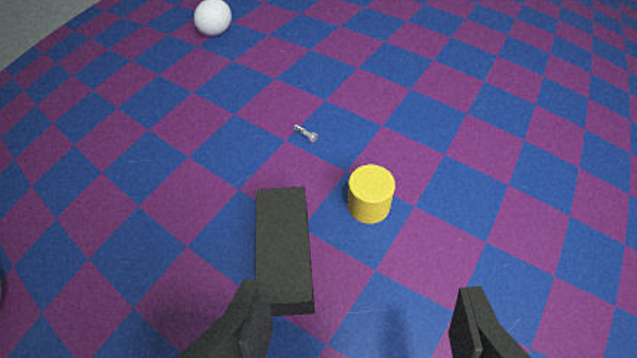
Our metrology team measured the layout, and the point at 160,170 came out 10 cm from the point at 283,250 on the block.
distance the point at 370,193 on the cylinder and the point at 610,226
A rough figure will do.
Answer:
15 cm
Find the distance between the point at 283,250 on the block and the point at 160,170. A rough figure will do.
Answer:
10 cm
